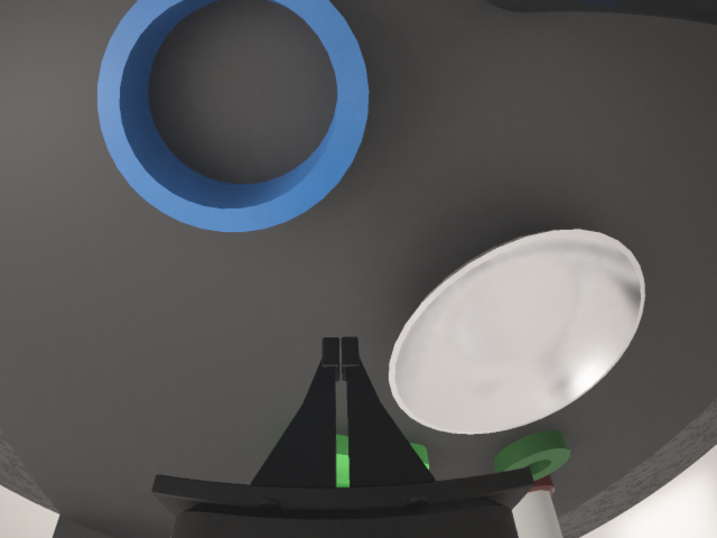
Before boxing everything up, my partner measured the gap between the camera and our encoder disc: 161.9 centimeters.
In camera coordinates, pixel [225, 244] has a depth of 16.6 centimeters.
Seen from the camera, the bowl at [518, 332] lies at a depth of 20.3 centimeters.
